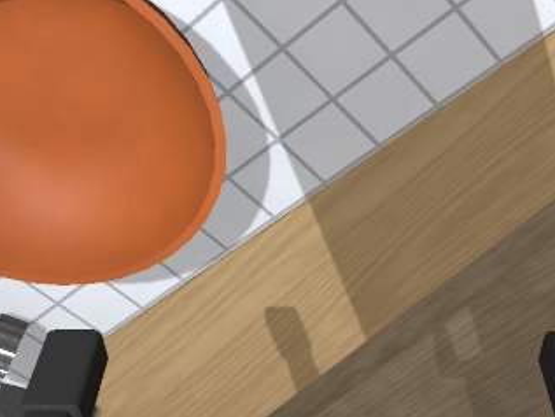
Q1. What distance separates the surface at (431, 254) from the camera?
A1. About 0.25 m from the camera.

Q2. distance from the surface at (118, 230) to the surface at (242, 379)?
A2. Looks like 0.102 m.

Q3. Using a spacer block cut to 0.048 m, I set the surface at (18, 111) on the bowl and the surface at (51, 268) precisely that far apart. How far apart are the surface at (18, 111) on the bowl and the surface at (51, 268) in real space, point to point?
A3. It comes to 0.048 m.

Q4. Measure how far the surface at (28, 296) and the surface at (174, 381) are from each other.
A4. I get 0.068 m.

